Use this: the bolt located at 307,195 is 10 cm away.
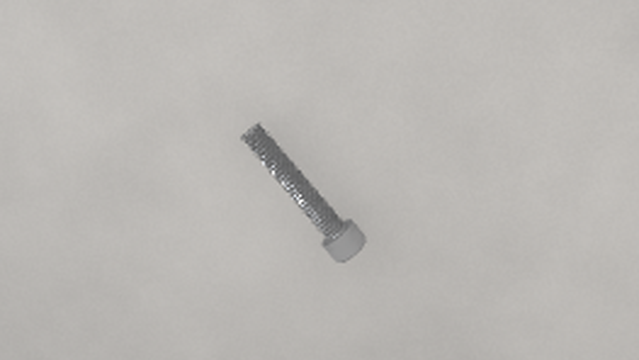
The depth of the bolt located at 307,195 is 10 cm.
